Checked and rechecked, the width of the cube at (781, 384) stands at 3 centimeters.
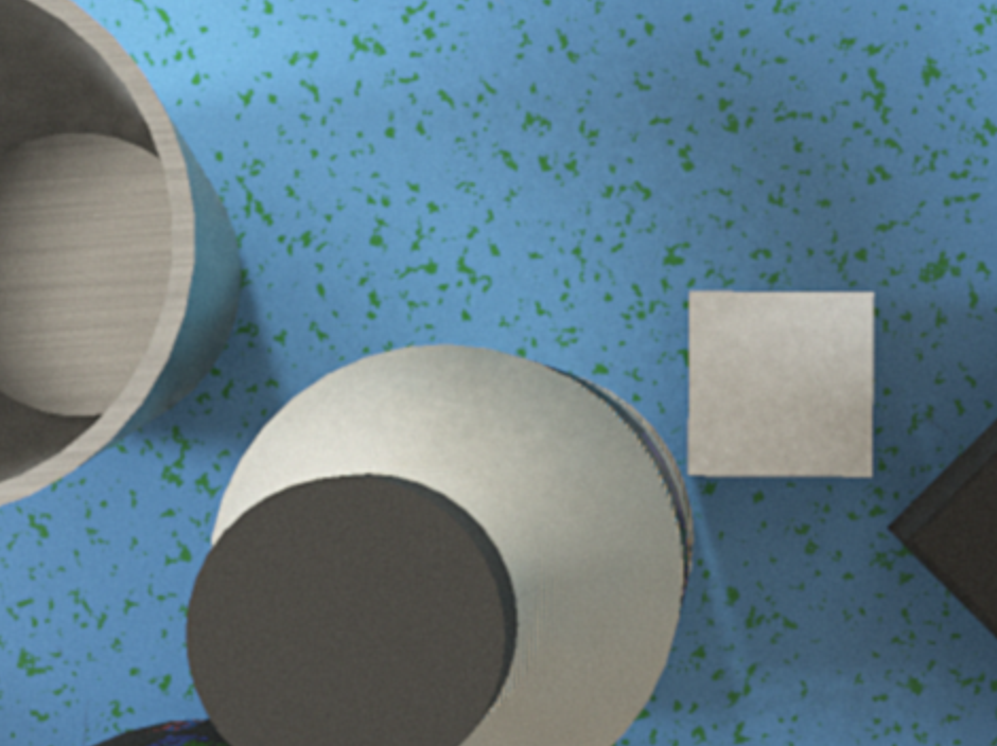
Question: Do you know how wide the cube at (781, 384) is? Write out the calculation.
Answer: Actual size = 3.0 cm, as given
Answer: 3.0 cm
